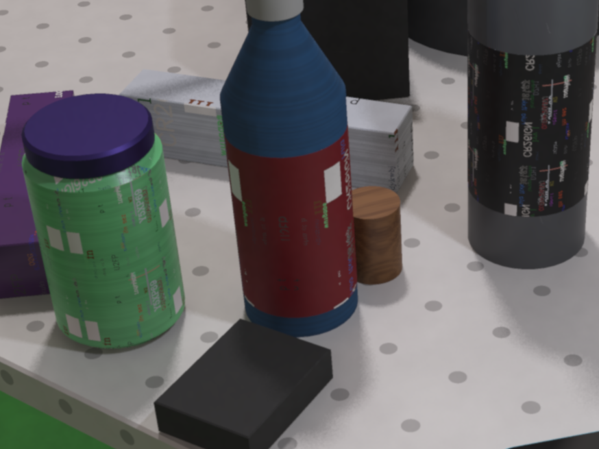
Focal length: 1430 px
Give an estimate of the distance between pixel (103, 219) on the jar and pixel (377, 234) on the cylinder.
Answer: Somewhere around 170 mm.
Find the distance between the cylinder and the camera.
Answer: I'd estimate 866 mm.
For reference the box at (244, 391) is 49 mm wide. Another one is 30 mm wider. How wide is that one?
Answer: That comes to 79 mm.
